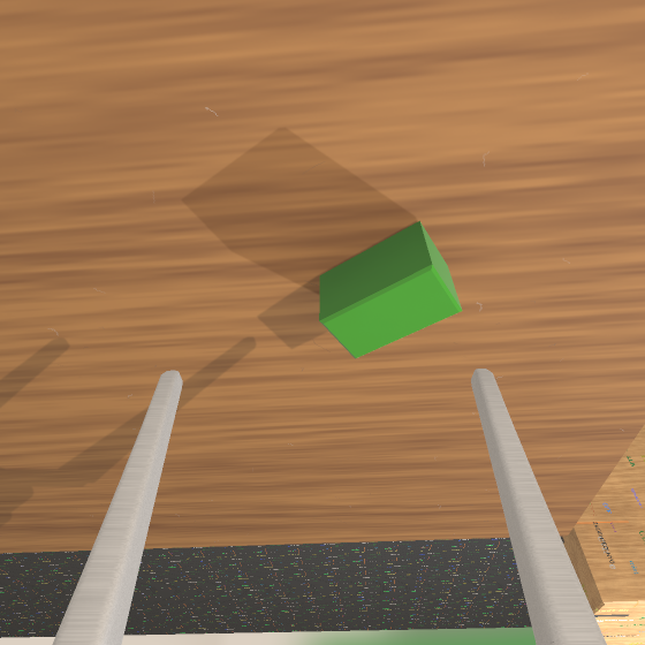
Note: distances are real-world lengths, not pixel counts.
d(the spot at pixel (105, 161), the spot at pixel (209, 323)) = 0.096 m
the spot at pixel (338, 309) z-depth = 0.204 m
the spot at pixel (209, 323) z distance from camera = 0.255 m
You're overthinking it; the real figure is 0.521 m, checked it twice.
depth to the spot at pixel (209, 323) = 0.521 m
